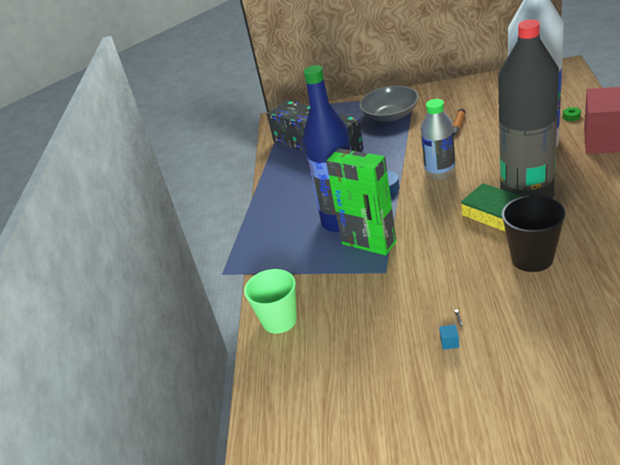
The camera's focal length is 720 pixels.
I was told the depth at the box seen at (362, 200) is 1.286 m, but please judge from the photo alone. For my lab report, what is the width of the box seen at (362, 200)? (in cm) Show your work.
Distance ≈ 119.2 cm
Edge pixels: (335, 205), (390, 198)
Size in pixels = sqrt((390 - 335)^2 + (205 - 198)^2) = 55 px
Actual size = distance * size in pixels / focal length = 119.2 * 55 / 720 = 9.1 cm
